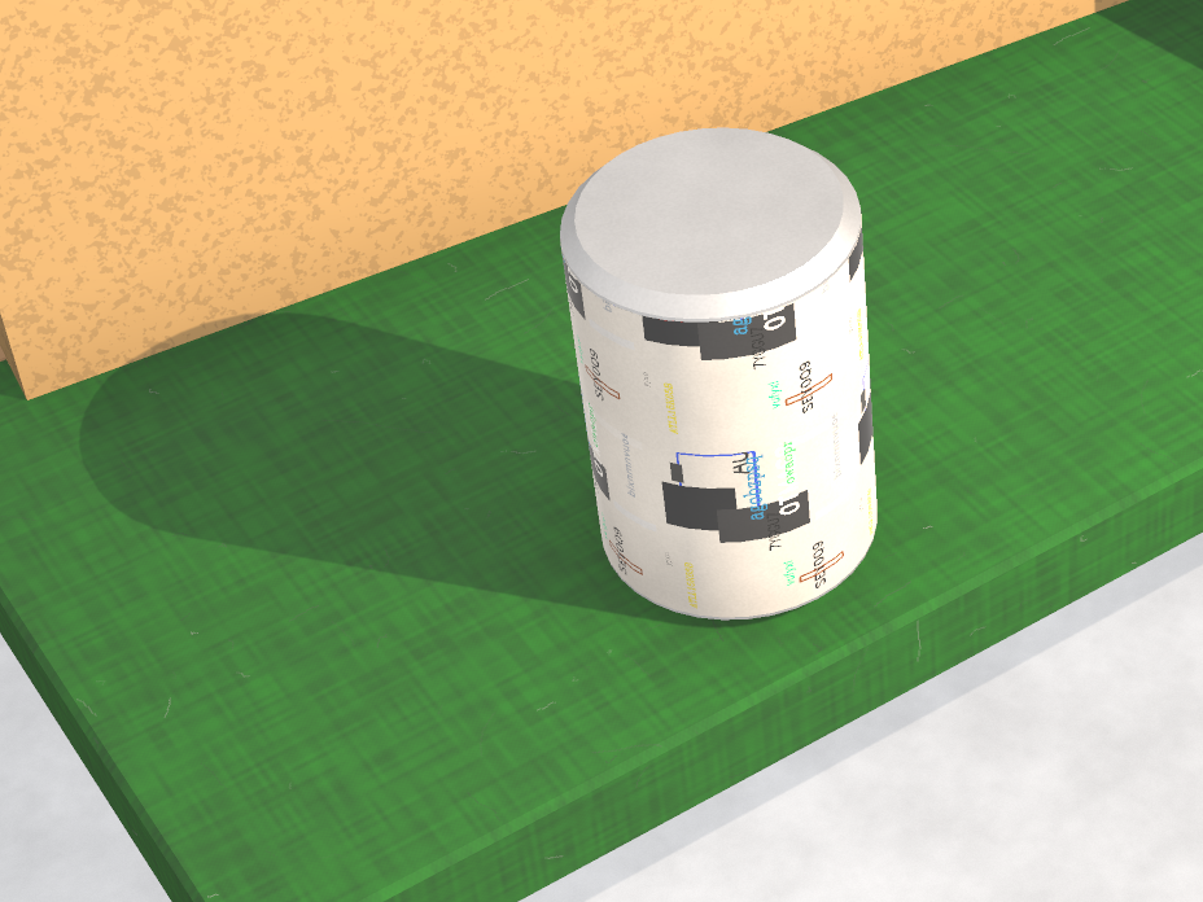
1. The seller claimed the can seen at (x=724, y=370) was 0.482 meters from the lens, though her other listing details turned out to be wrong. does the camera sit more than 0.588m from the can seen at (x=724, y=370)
yes
